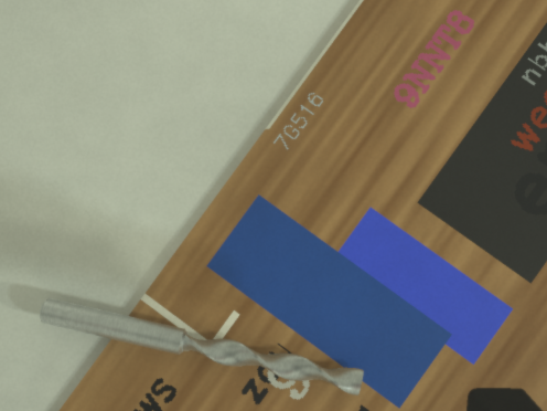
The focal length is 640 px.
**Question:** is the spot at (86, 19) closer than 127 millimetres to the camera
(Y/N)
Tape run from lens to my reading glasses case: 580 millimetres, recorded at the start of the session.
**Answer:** N.

